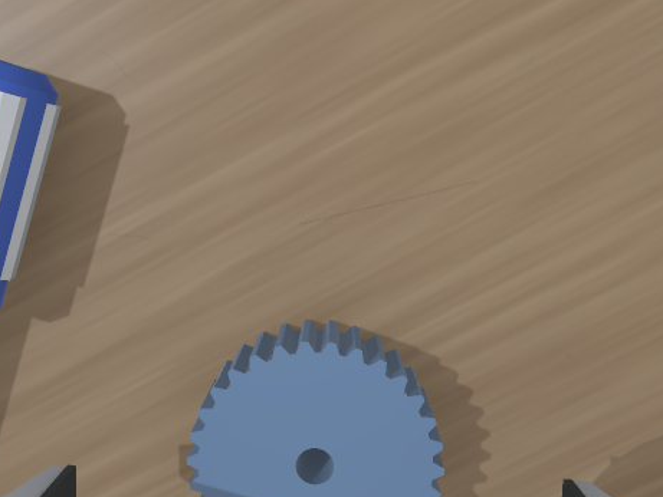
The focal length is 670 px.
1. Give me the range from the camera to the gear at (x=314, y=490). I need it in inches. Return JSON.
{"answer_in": 5.4}
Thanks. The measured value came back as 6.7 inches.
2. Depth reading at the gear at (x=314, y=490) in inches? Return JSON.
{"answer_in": 6.7}
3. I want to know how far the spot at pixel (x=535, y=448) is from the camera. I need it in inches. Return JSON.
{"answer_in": 7.5}
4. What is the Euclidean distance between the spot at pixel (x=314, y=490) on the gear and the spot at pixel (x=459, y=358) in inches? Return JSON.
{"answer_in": 2.1}
